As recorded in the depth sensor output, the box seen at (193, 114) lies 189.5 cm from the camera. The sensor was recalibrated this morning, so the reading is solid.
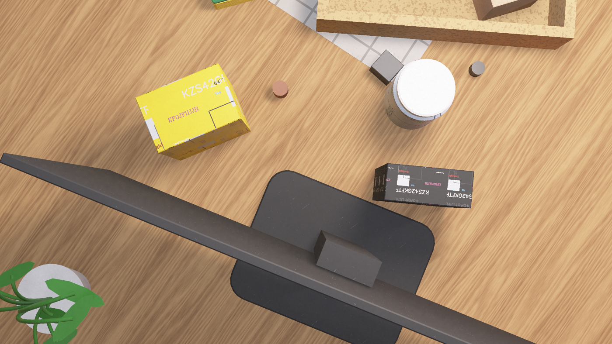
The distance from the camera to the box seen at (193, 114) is 189.5 cm.
